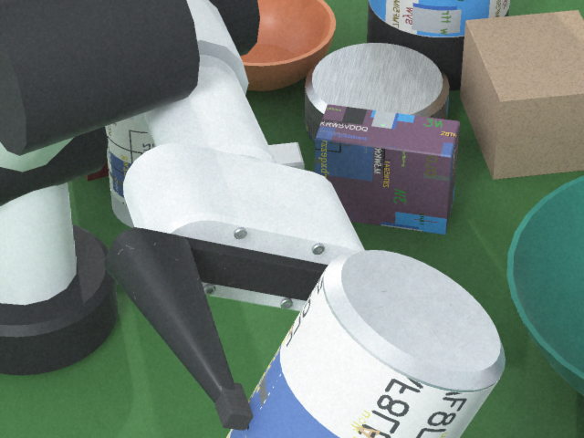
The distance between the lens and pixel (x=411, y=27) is 101.5 cm.
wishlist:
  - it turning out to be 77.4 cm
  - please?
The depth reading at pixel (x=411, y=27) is 101.5 cm.
